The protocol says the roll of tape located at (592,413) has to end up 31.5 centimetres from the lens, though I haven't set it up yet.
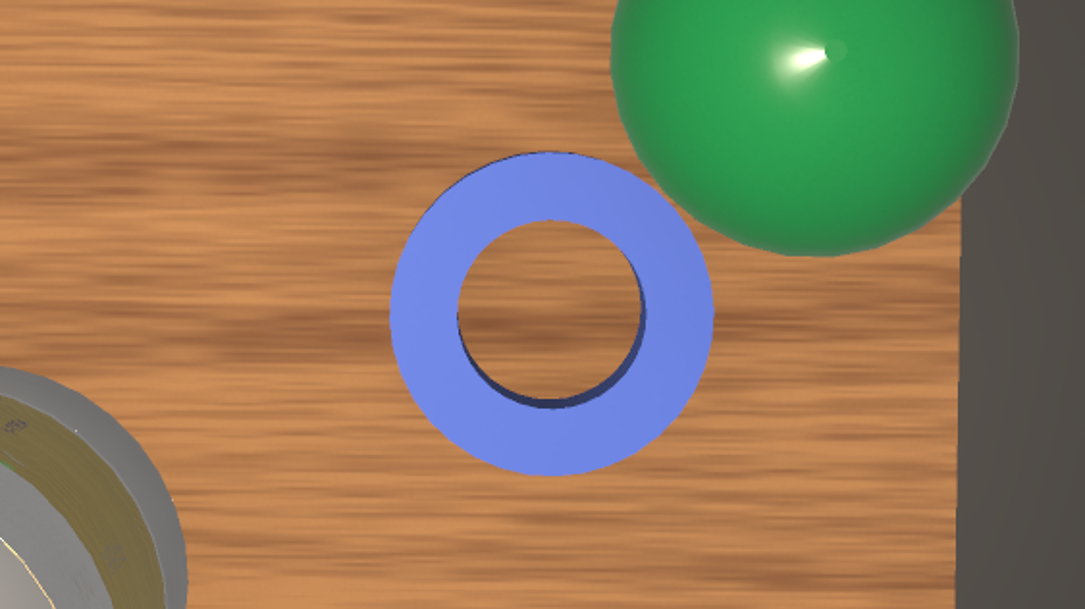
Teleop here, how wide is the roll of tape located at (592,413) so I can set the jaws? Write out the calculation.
Distance ≈ 55.8 cm
Edge pixels: (417, 224), (684, 403)
Span in pixels = sqrt((684 - 417)^2 + (403 - 224)^2) = 321 px
Focal length ≈ 3310 px
Actual span = distance * span in pixels / focal length = 55.8 * 321 / 3310 = 5.4 cm
